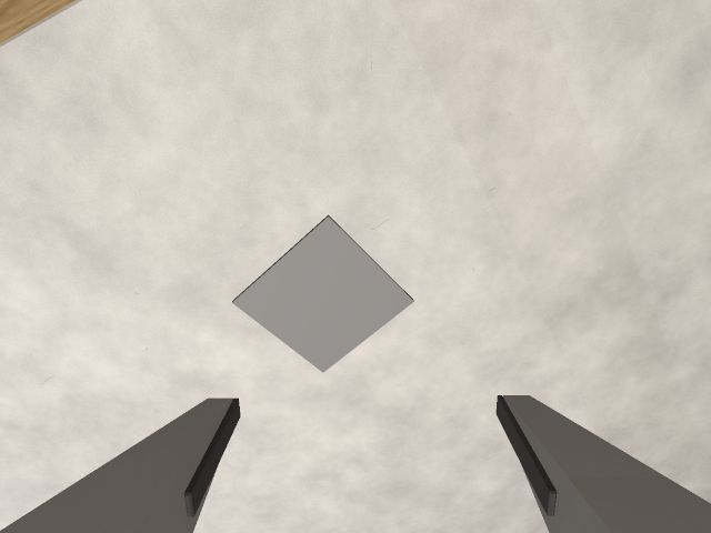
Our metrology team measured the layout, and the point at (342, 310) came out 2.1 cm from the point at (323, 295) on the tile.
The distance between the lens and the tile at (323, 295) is 34.2 cm.
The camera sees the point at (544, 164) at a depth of 31.6 cm.
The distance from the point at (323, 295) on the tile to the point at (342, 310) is 2.1 cm.
